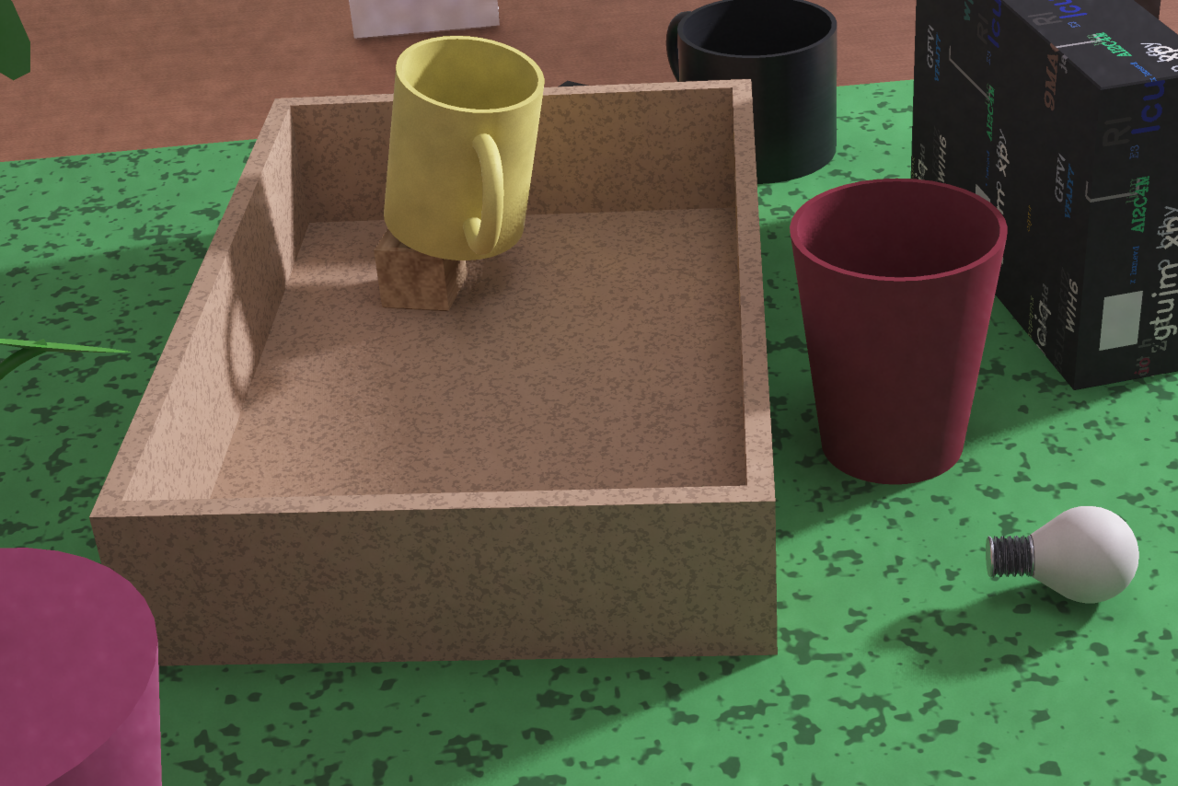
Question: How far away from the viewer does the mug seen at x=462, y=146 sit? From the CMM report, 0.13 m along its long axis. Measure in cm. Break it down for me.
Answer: Physical size = 13.0 cm (given)
Edge pixels: (451, 258), (473, 37)
Size in pixels = sqrt((473 - 451)**2 + (258 - 37)**2) = 222 px
Focal length ~ 1890 px
Depth = focal length * physical size / size in pixels = 1890 * 13.0 / 222 = 110.7 cm
